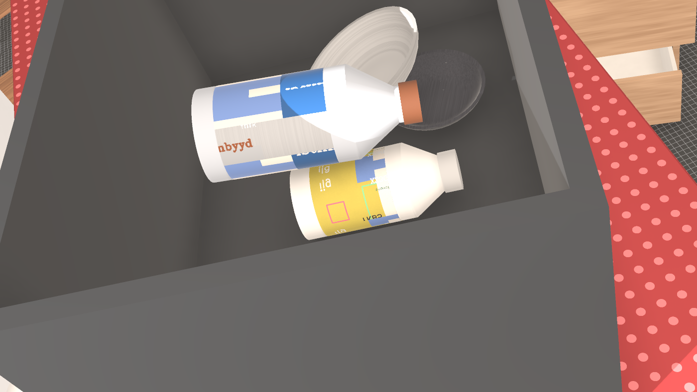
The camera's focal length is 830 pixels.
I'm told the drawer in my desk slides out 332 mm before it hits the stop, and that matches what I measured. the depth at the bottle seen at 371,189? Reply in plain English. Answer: Measured from the camera, the bottle seen at 371,189 is 591 mm away.
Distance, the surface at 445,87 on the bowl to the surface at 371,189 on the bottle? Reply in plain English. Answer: The direct distance between the surface at 445,87 on the bowl and the surface at 371,189 on the bottle works out to 149 mm.
